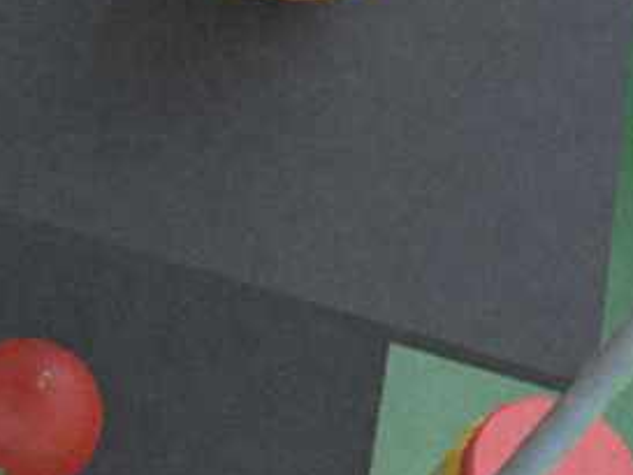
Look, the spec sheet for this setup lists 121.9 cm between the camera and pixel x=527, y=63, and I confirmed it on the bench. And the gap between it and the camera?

121.9 cm

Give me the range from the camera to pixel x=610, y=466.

Approximately 139.3 cm

